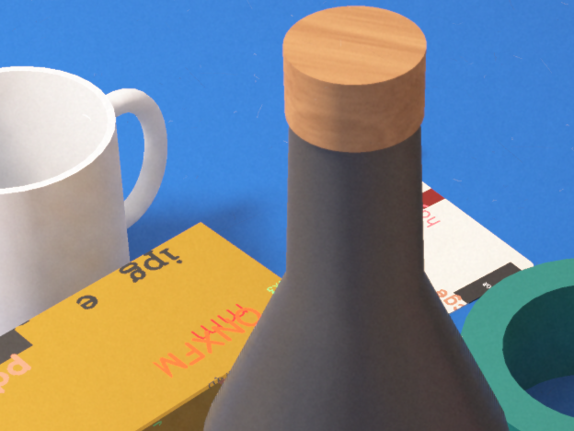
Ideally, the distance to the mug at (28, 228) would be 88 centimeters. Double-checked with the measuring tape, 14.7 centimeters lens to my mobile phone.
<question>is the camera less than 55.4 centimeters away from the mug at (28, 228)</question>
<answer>no</answer>
